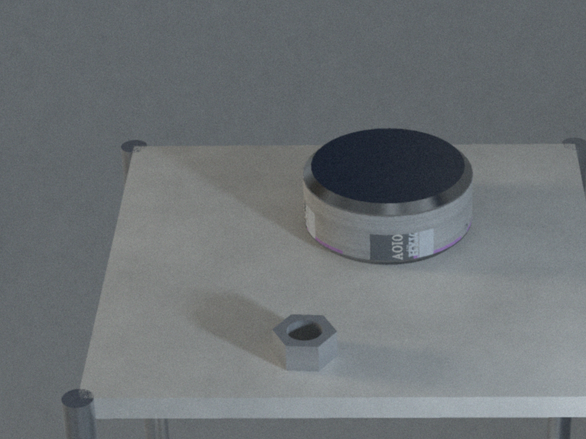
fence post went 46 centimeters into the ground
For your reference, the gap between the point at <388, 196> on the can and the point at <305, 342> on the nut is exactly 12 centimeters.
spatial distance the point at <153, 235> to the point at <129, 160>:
10.5 centimeters
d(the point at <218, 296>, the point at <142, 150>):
18 centimeters
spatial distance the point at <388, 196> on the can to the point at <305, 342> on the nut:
12 centimeters
